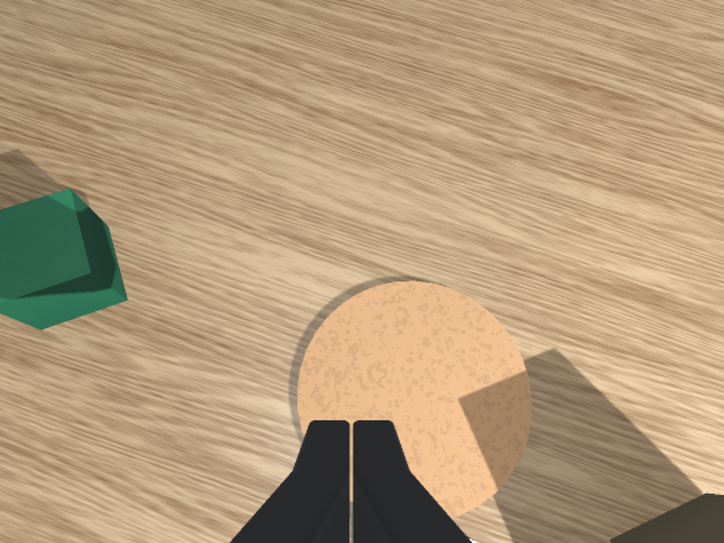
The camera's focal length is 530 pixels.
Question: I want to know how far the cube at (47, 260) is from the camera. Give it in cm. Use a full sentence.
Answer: The cube at (47, 260) is at a depth of 21 centimetres.

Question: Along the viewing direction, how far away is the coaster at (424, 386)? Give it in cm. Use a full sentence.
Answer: Relative to the camera, the coaster at (424, 386) sits at a depth of 23 centimetres.

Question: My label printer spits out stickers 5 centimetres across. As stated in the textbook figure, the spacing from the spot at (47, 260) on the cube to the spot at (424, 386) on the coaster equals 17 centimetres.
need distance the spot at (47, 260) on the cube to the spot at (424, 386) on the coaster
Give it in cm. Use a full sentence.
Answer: The spot at (47, 260) on the cube and the spot at (424, 386) on the coaster are 17 centimetres apart.

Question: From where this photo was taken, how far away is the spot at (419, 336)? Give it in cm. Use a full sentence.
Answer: The depth at the spot at (419, 336) is 25 centimetres.

